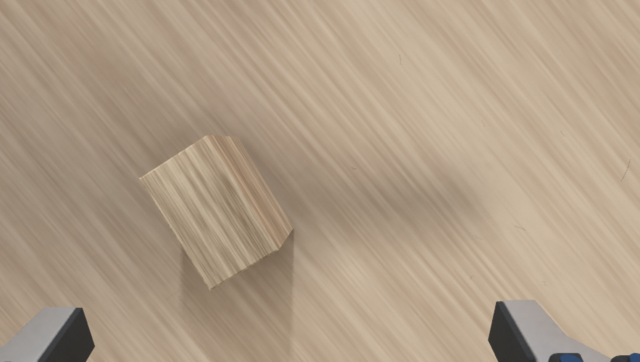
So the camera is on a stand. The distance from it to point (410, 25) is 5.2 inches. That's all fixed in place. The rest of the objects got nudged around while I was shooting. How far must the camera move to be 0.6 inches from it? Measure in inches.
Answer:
That would be 4.6 inches.
